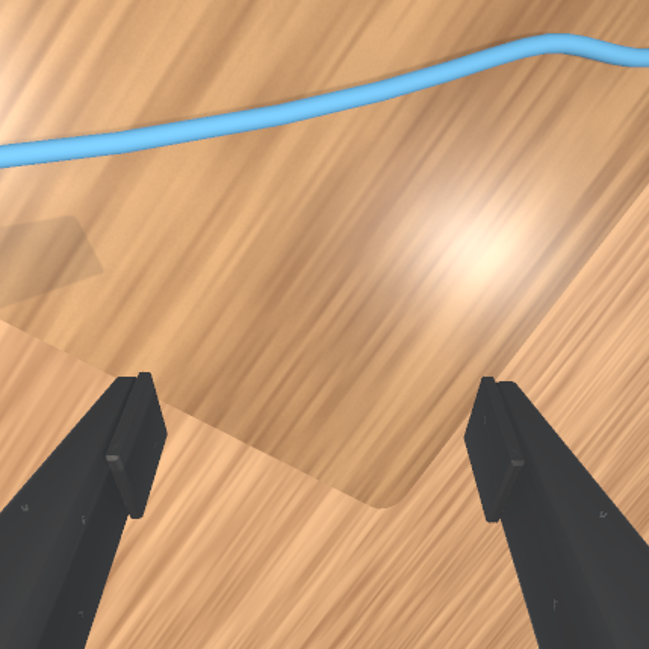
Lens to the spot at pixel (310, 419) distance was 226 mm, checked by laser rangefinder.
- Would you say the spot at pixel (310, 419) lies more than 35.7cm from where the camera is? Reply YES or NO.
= NO
